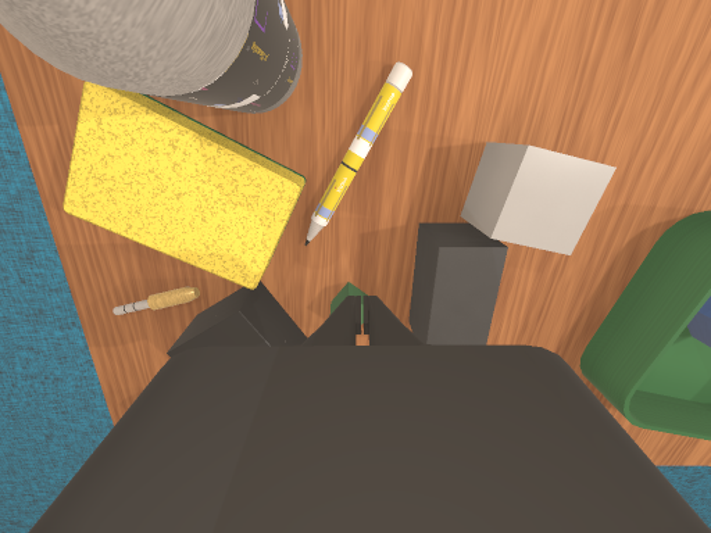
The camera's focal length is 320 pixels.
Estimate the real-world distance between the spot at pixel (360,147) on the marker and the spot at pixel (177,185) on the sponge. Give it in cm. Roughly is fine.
Roughly 10 cm
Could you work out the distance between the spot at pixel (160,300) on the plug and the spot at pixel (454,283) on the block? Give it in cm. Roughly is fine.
Roughly 20 cm
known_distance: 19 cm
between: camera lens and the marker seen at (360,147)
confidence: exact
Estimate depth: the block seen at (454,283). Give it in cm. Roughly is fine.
Roughly 18 cm
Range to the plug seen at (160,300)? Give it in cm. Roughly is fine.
Roughly 23 cm
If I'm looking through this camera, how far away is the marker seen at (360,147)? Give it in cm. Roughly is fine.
19 cm
